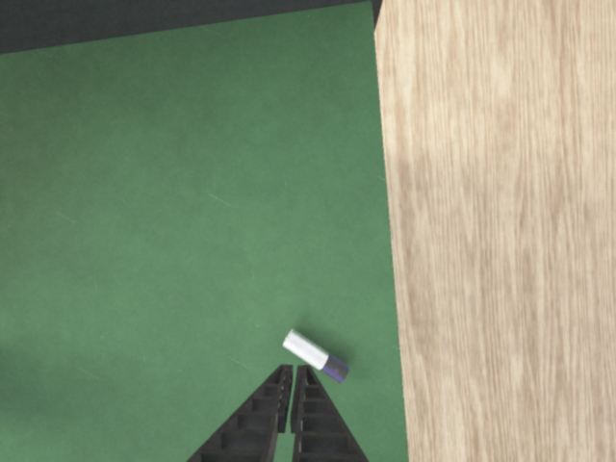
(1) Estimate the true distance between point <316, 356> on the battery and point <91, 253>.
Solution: It comes to 248 mm.
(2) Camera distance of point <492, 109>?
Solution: Looks like 1050 mm.
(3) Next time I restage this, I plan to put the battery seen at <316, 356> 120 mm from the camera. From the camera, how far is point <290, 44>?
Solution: That's 284 mm.
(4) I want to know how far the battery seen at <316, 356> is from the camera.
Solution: Depth: 284 mm.
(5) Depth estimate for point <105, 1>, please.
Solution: Around 247 mm.
